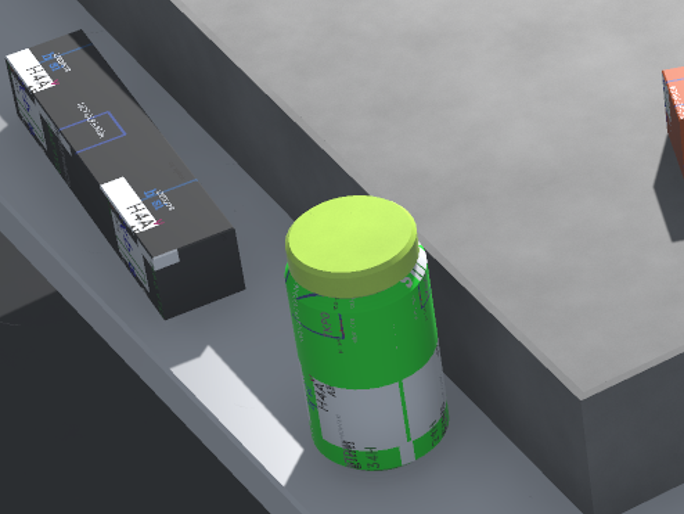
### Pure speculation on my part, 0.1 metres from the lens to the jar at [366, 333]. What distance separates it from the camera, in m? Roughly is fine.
1.8

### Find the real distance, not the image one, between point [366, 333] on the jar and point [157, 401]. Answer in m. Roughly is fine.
1.1

